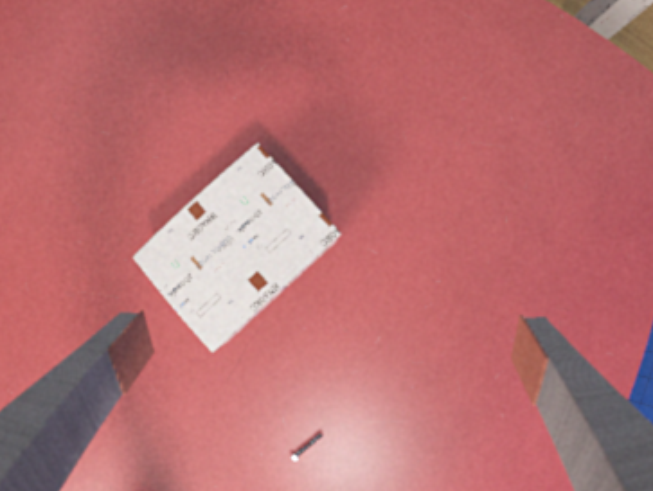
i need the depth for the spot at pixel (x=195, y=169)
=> ~45.3cm.
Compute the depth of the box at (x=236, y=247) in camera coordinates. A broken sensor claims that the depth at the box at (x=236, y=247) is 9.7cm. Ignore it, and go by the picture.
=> ~36.2cm.
